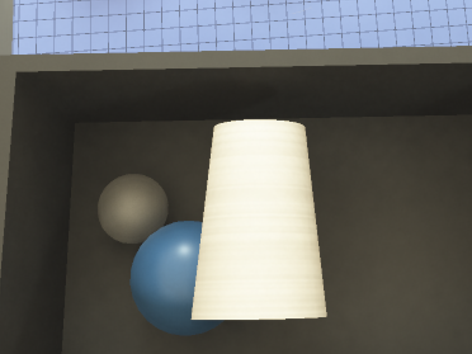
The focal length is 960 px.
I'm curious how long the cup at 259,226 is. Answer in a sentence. The span of the cup at 259,226 along its longest direction is 10.4 cm.
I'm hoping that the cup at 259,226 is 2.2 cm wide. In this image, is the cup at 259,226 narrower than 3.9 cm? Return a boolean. False
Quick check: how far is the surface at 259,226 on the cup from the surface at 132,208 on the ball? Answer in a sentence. As the crow flies, the surface at 259,226 on the cup to the surface at 132,208 on the ball is 11.1 cm.
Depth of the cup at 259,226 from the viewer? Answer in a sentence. The cup at 259,226 has a depth from the camera of 49.6 cm.
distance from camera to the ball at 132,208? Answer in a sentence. In camera coordinates, the ball at 132,208 has a depth of 57.2 cm.
